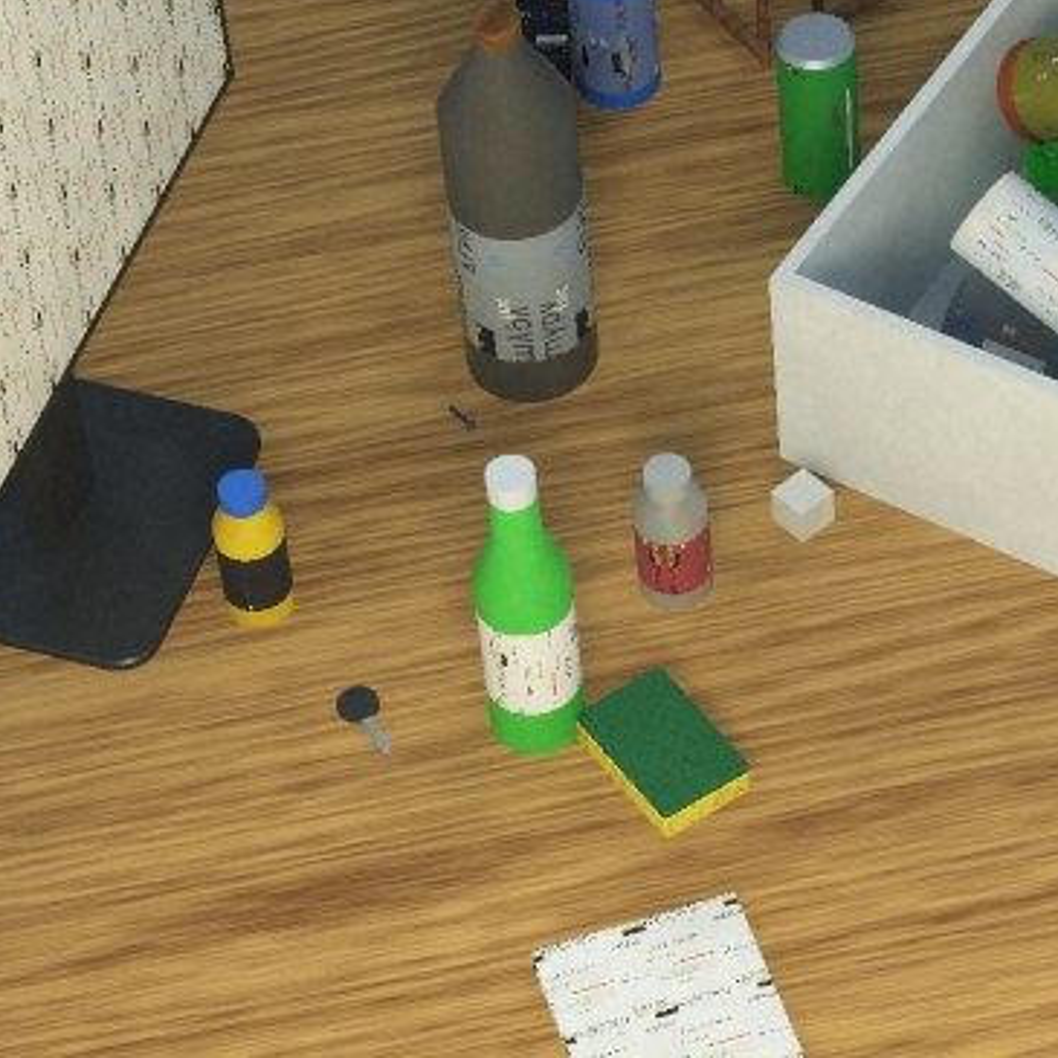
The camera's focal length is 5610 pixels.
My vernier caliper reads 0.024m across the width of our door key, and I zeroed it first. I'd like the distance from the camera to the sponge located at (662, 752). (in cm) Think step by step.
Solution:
Physical size ≈ 6.8 cm
Endpoints: (624, 786), (702, 717)
Size in the image = √((702 − 624)² + (786 − 717)²) = 104 px
Depth = focal length × physical size / size in the image = 5610 × 6.8 / 104 = 366.8 cm
